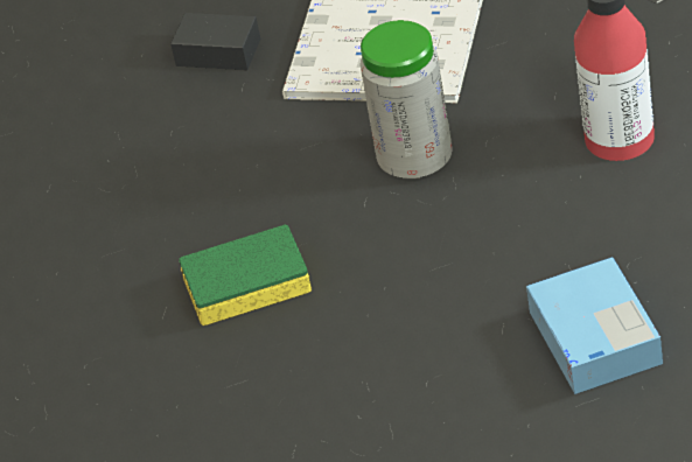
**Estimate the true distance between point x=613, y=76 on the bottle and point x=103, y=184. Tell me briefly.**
About 0.44 meters apart.

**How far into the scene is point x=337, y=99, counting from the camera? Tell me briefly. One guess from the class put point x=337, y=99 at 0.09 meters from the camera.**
Around 2.4 meters.

